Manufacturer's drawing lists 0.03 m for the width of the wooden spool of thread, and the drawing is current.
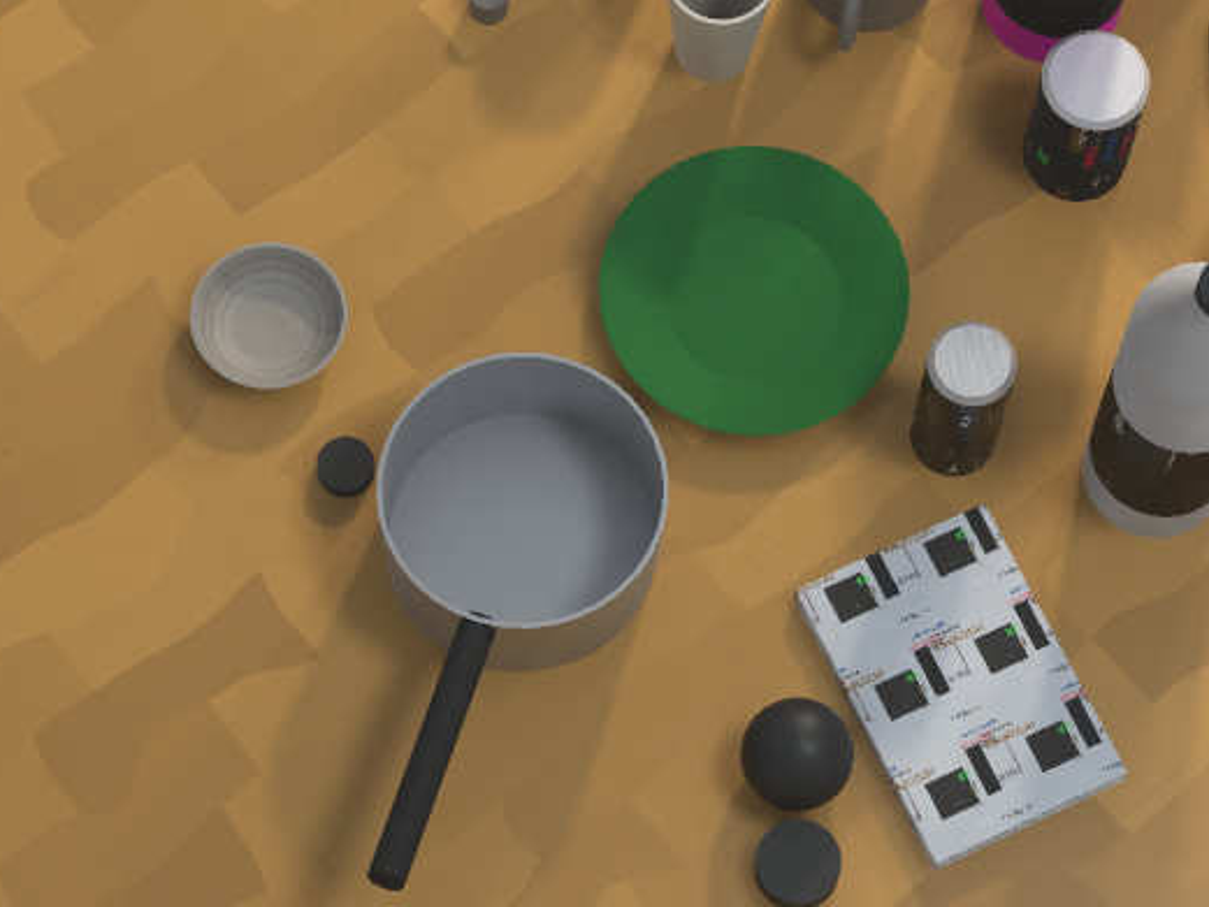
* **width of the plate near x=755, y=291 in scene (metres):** 0.19
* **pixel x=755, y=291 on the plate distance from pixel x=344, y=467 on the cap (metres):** 0.28
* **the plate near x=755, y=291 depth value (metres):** 2.97
